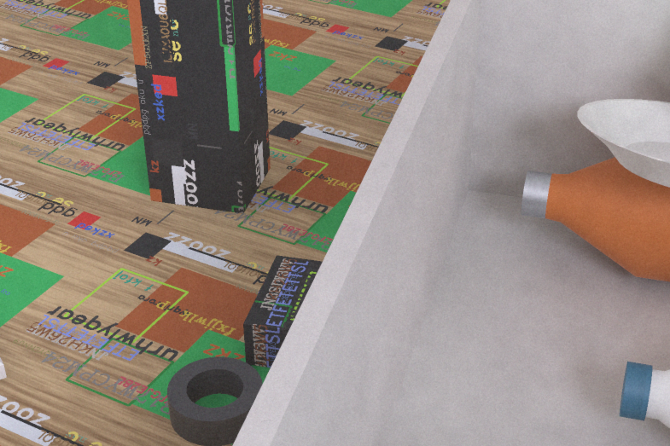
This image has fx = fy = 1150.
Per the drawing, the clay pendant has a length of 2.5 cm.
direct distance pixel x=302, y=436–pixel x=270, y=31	69.3 cm
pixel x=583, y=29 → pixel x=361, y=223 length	31.2 cm
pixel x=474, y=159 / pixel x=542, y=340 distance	17.6 cm
